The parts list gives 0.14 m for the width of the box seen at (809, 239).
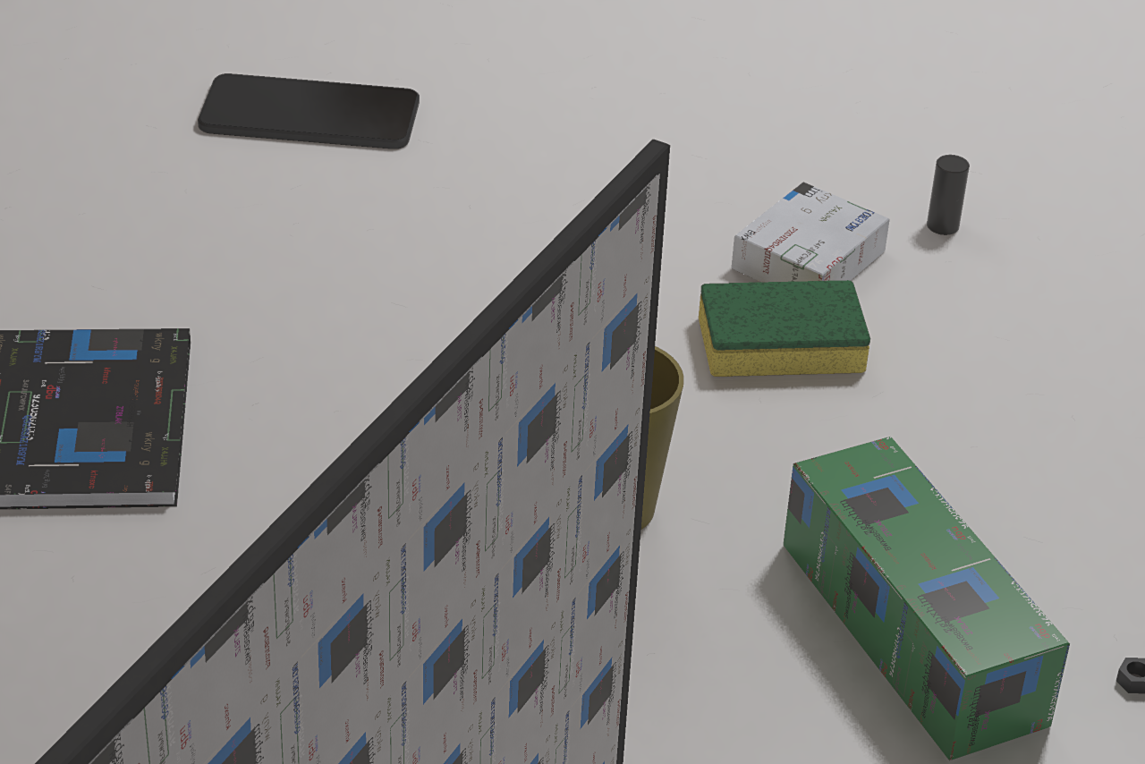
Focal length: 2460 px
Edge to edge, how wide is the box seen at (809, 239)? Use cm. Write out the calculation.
Actual span = 14.0 cm, as given
Answer: 14.0 cm
